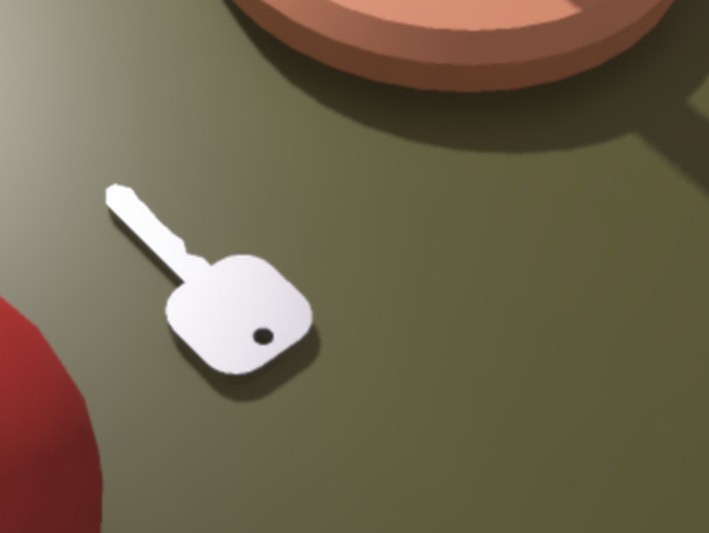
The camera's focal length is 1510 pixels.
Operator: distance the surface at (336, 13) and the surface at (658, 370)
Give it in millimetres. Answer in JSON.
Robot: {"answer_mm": 98}
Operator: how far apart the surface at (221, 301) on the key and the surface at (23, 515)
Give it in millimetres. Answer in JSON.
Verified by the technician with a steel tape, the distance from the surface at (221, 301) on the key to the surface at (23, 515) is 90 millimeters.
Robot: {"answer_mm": 90}
